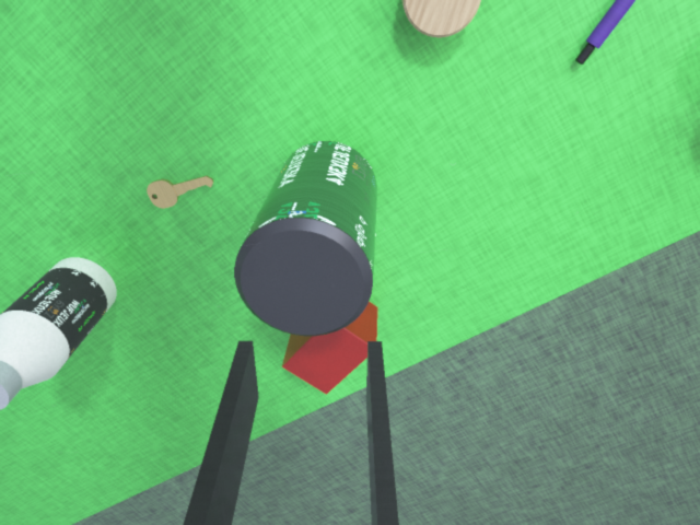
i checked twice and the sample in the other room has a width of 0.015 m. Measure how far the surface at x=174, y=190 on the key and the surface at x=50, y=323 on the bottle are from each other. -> 0.116 m
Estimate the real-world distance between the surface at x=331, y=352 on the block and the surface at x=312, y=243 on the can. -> 0.142 m
